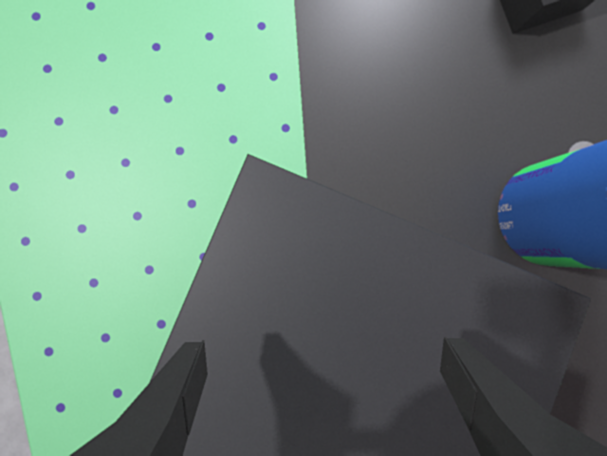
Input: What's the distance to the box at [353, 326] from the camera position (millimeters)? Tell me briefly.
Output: It's roughly 228 mm from the lens.
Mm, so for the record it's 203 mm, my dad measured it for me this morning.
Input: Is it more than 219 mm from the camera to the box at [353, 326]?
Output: No
